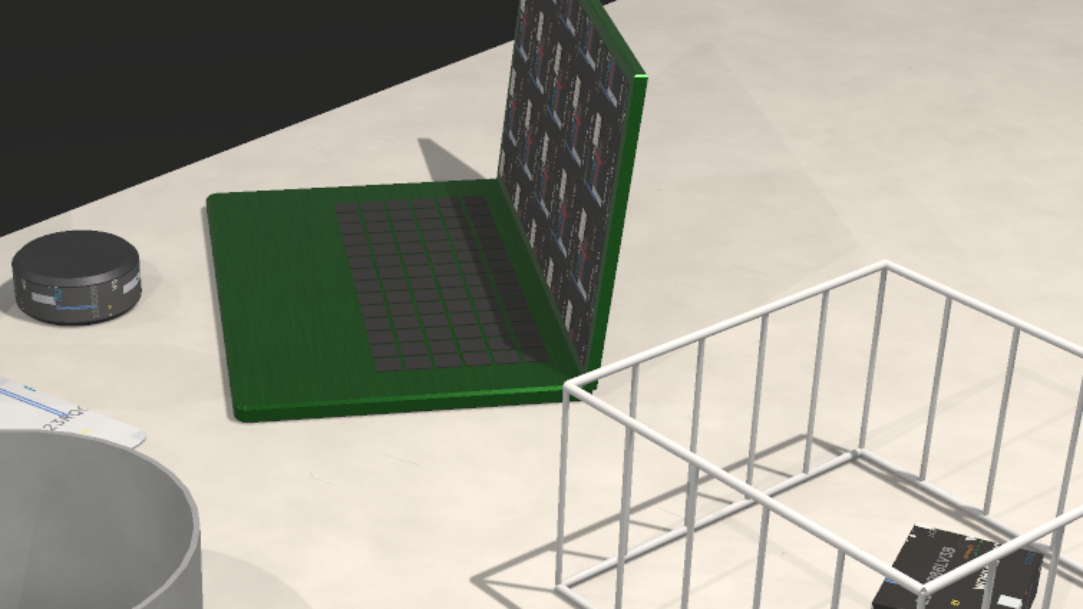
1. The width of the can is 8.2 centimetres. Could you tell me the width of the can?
8.2 centimetres
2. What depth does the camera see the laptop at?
149.3 centimetres
